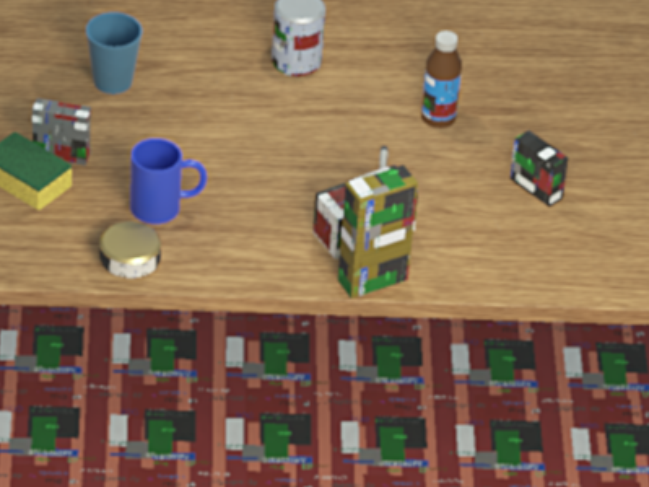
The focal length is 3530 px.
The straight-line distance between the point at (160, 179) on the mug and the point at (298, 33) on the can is 0.38 metres.
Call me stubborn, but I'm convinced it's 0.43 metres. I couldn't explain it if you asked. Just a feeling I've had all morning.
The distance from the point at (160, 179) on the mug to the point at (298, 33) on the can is 0.38 metres.
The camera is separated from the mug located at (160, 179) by 4.89 metres.
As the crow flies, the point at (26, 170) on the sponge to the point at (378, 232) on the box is 0.52 metres.
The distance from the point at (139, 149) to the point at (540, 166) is 0.57 metres.
